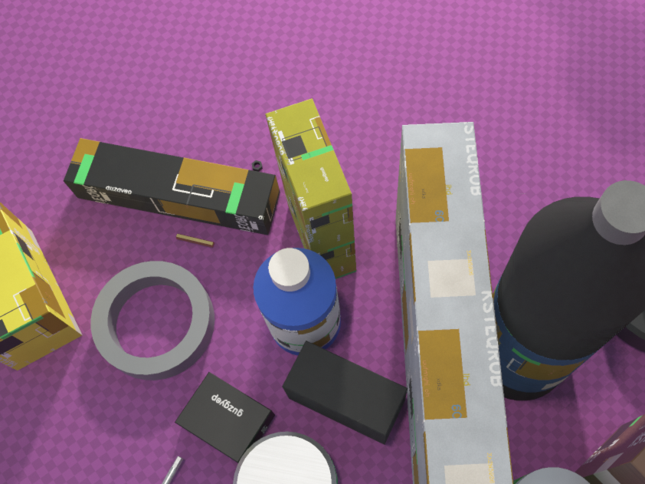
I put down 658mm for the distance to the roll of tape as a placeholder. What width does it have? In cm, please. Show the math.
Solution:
Depth: about 66.5 cm
Edge pixels: (110, 363), (195, 277)
Size in pixels = sqrt((195 - 110)^2 + (363 - 277)^2) = 121 px
Focal length: about 740 px
Actual size = depth * size in pixels / focal length = 66.5 * 121 / 740 = 10.9 cm
